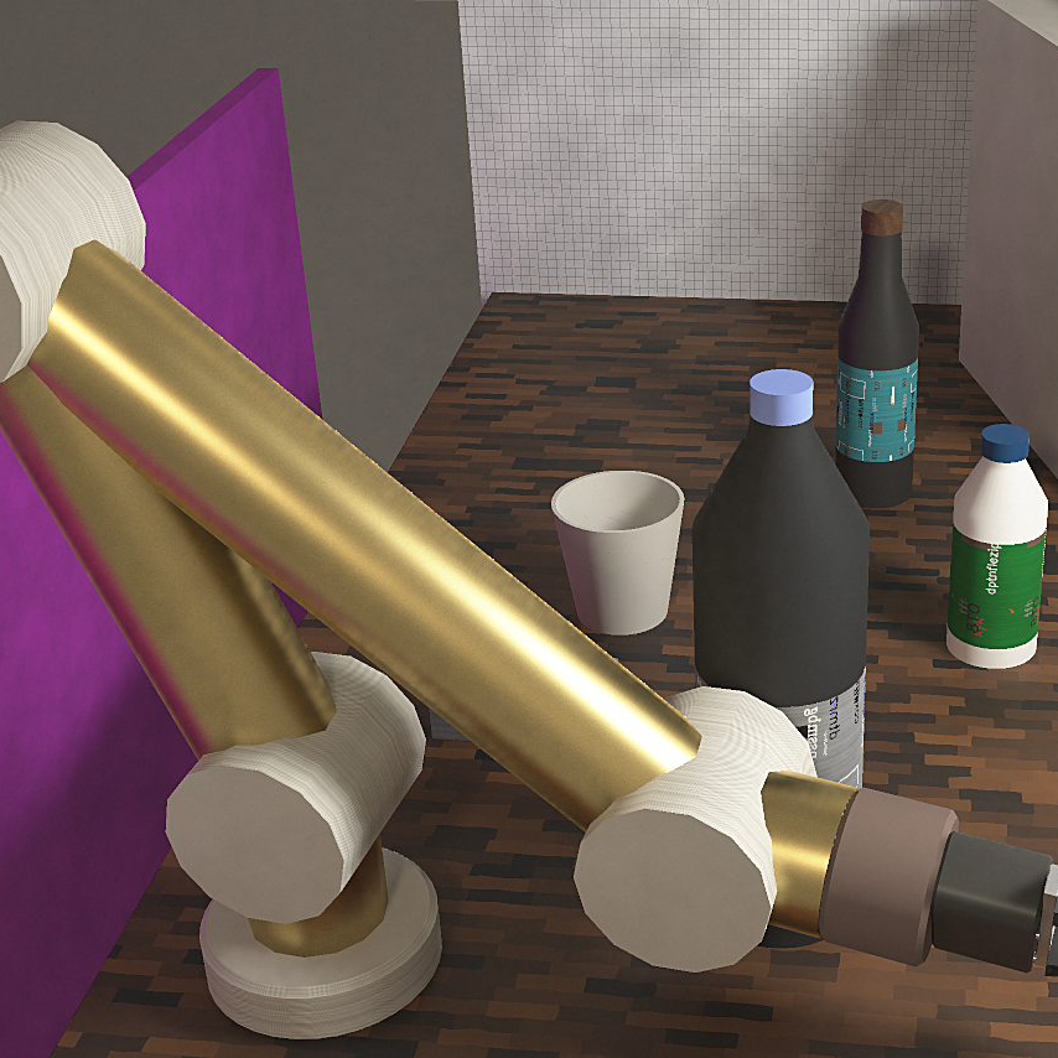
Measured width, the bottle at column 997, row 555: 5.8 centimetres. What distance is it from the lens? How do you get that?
Real size ~ 5.8 cm (from the question)
Edges: (951, 543), (1043, 549)
Size in pixels = sqrt((1043 - 951)**2 + (549 - 543)**2) = 92 px
Focal length ~ 1870 px
Distance from the camera = focal length * real size / size in pixels = 1870 * 5.8 / 92 = 117.9 cm
